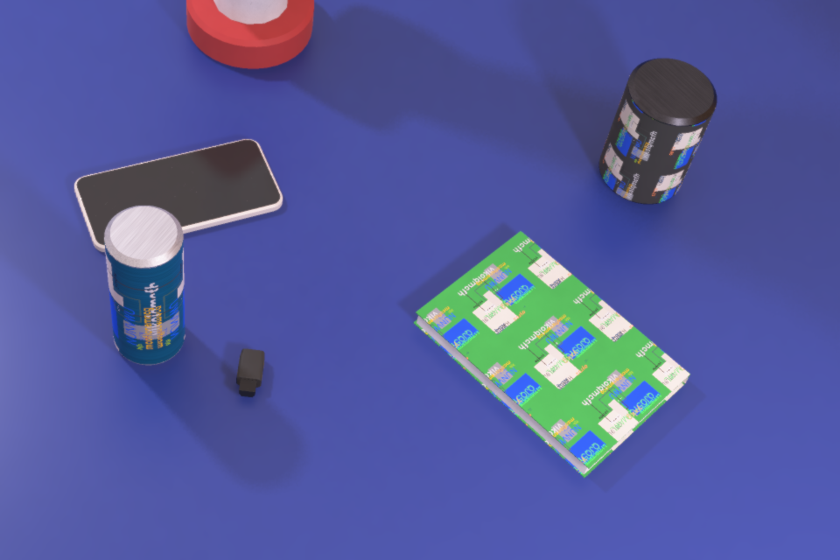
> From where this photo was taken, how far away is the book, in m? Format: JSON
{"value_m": 1.072}
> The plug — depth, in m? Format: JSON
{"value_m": 1.03}
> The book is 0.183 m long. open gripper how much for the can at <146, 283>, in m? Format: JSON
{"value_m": 0.051}
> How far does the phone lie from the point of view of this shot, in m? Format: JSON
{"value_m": 1.126}
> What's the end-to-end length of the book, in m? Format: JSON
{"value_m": 0.183}
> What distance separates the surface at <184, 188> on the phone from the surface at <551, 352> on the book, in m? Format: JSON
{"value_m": 0.326}
